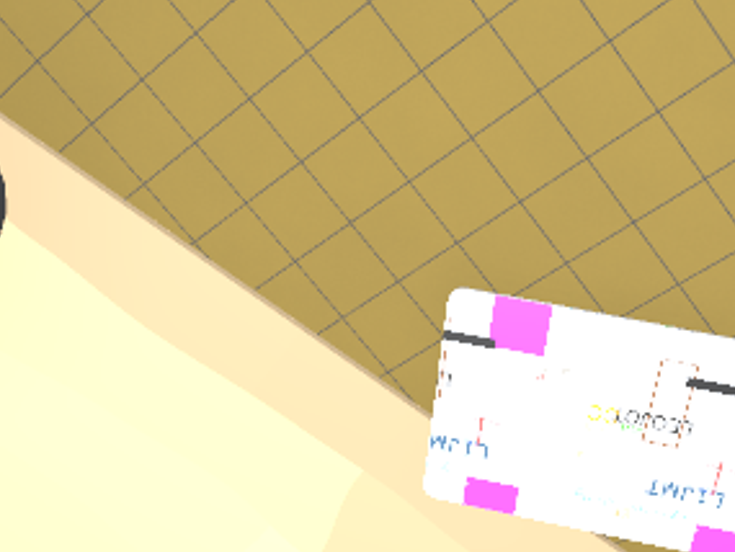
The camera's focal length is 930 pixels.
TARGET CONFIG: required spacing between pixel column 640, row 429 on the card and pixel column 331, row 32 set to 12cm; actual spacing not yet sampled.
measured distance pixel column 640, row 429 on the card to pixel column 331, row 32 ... 10cm
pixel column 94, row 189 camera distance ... 20cm
